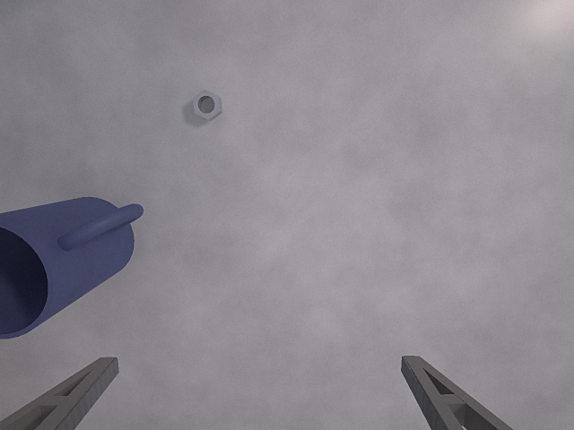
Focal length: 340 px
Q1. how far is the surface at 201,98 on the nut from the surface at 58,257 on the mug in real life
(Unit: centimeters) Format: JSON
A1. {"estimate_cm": 14}

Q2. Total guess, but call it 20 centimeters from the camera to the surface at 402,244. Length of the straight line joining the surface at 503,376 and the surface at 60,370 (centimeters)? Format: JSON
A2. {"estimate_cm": 40}

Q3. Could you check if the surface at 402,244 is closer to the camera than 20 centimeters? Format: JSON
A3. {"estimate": false}

